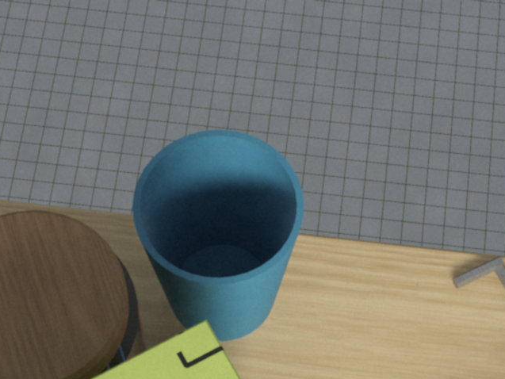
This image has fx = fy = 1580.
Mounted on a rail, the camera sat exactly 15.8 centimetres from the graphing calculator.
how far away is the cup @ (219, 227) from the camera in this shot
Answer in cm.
About 74.9 centimetres
